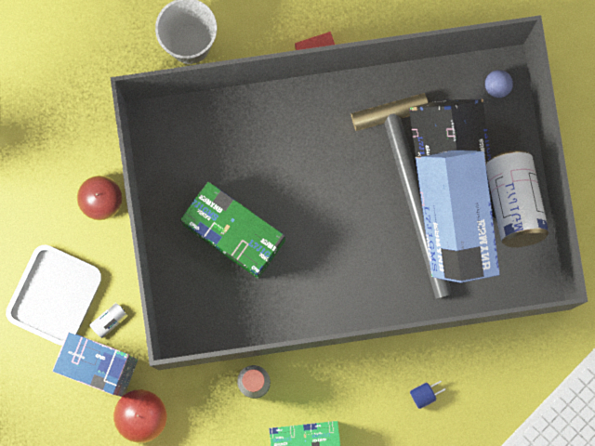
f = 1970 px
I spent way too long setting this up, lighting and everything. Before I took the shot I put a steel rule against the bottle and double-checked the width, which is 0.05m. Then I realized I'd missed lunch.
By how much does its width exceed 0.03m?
0.02m.

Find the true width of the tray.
0.12m.

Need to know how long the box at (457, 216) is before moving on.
0.2m.

